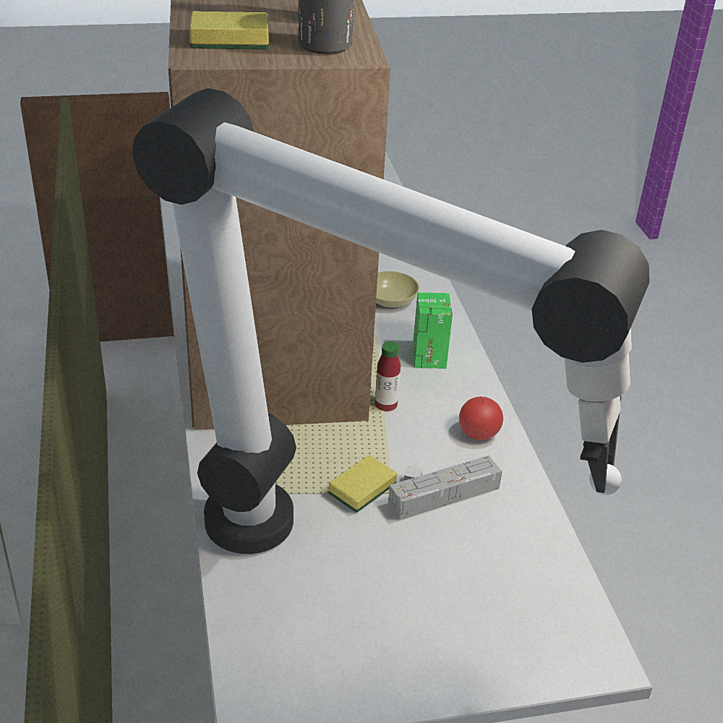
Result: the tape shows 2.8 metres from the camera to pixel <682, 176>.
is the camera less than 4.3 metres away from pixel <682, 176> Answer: yes
